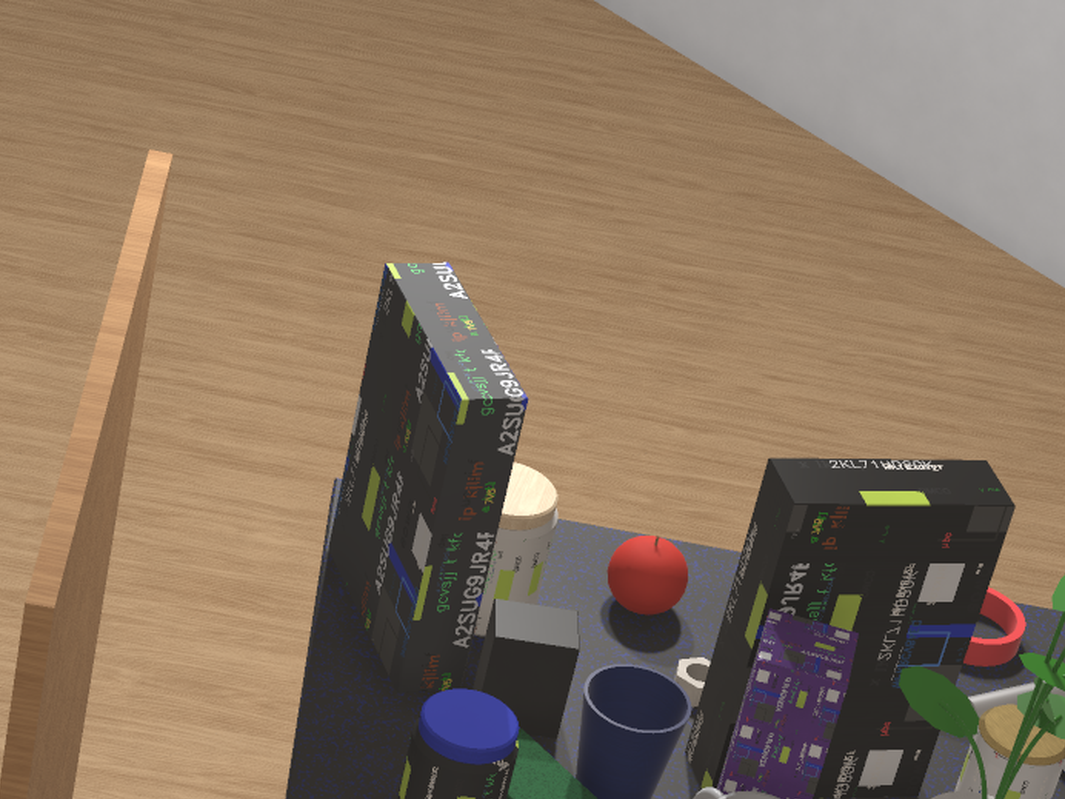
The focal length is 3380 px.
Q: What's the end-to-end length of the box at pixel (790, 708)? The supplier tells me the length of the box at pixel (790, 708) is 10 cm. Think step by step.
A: Actual size ≈ 10.0 cm, as given
There's nothing to calculate: the length is 10.0 cm.
